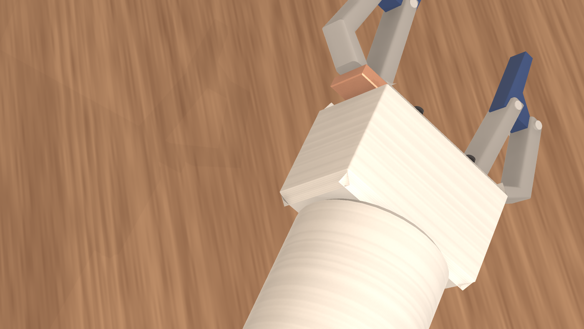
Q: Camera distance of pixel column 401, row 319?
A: 53.5cm.
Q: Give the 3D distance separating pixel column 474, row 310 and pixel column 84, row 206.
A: 24.3cm.
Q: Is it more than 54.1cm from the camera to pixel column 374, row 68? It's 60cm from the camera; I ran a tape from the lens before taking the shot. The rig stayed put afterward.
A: Yes.
